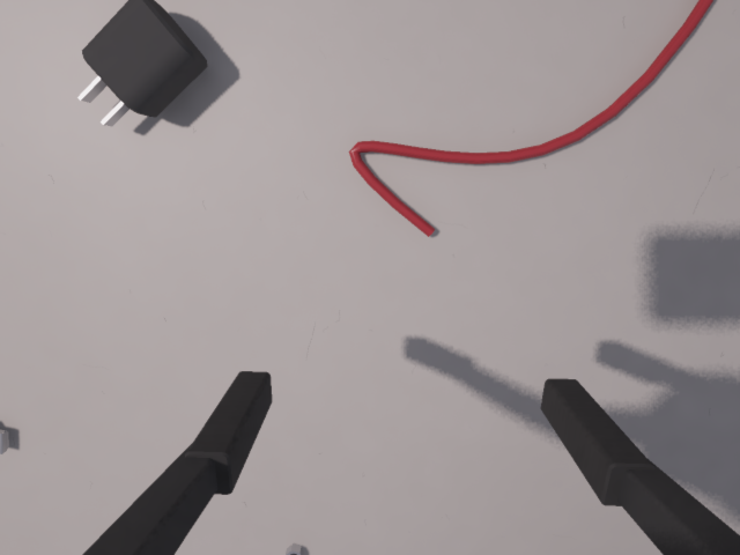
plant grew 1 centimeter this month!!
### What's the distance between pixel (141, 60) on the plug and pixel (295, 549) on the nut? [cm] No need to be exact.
27 centimeters

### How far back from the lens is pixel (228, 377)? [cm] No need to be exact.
22 centimeters

